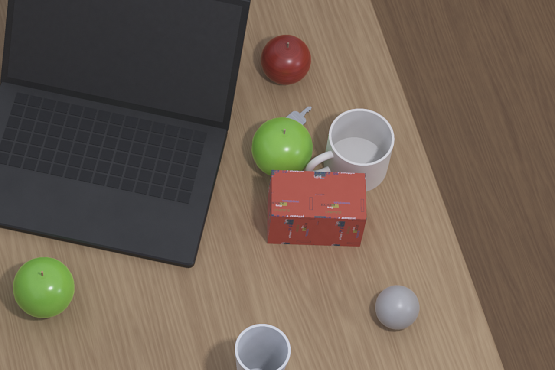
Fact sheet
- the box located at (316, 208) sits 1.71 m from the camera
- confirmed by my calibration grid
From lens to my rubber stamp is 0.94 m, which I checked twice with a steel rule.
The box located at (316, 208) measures 0.09 m across.
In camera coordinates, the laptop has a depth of 1.8 m.
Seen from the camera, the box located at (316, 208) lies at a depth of 1.71 m.
